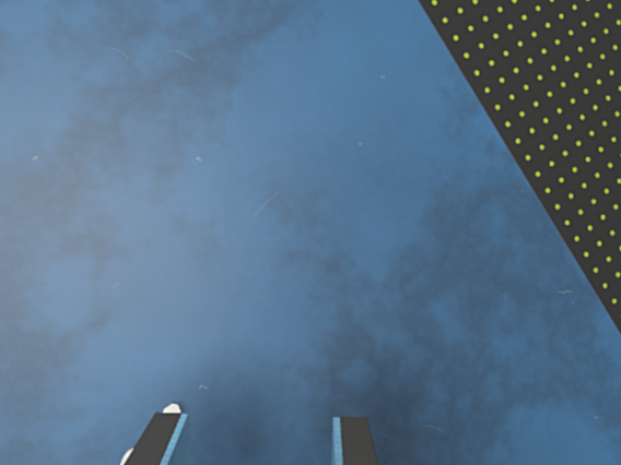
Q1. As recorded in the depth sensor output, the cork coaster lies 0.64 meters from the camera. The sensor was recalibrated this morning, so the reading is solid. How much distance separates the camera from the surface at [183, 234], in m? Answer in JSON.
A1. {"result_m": 0.193}

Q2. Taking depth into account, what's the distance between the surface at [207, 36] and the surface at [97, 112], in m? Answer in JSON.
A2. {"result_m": 0.059}

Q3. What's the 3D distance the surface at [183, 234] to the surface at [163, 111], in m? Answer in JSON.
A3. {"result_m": 0.054}

